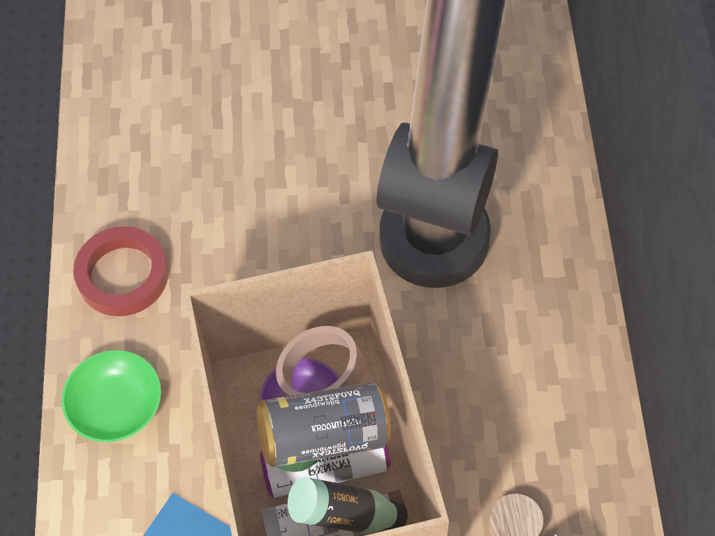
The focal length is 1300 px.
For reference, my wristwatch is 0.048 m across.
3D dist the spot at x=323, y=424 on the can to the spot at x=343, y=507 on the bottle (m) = 0.08
